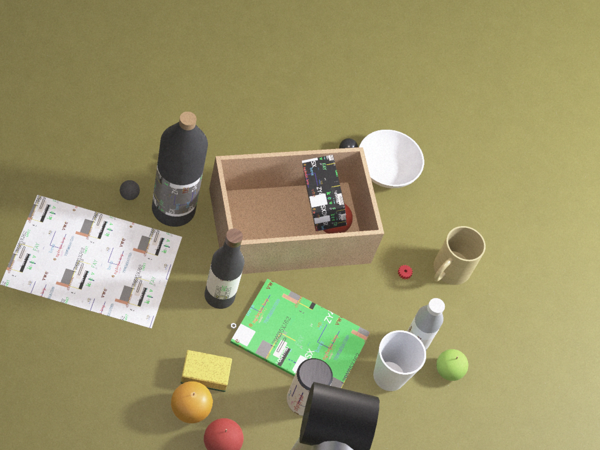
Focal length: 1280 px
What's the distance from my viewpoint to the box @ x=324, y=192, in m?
2.46 meters

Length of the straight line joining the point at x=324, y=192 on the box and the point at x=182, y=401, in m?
0.49 meters

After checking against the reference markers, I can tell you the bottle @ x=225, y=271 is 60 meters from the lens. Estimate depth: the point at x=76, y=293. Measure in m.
2.42 meters

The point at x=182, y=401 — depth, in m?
2.28 meters

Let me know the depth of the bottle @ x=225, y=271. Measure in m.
60 meters can't be right. It looks like about 2.33 meters.

